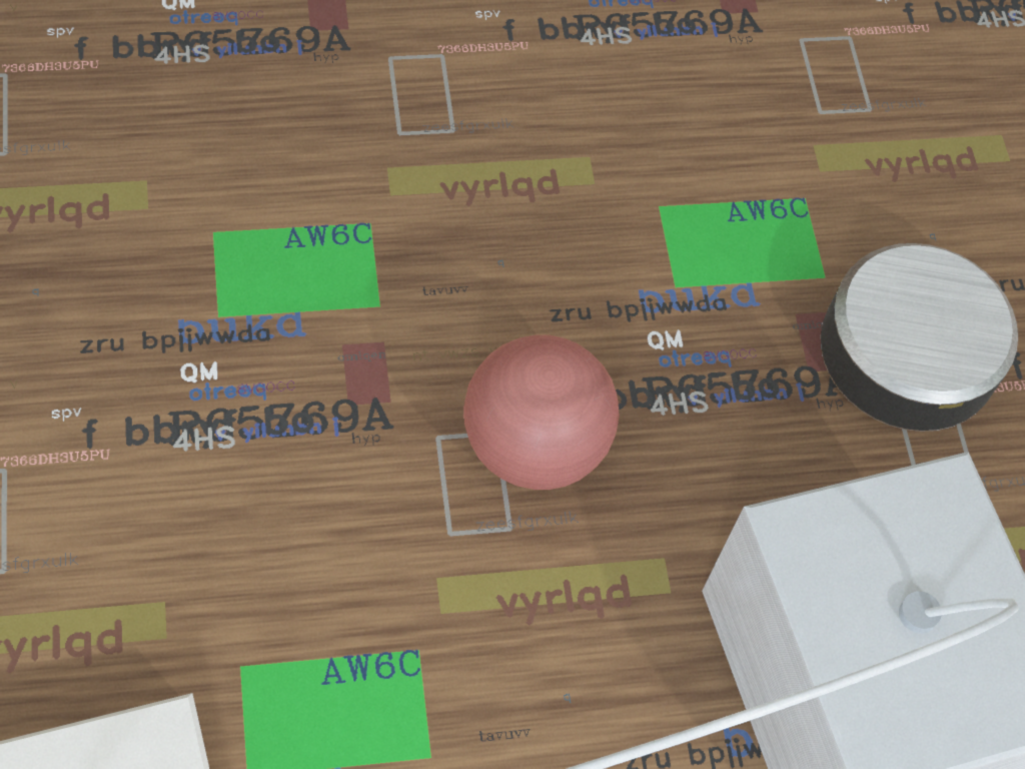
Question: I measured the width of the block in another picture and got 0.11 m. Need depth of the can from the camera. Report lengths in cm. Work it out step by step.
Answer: True size: about 8.4 cm
Edges: (834, 295), (1002, 379)
Apparent size = sqrt((1002 - 834)^2 + (379 - 295)^2) = 188 px
Focal length: about 1770 px
Depth = focal length * true size / apparent size = 1770 * 8.4 / 188 = 79.1 cm
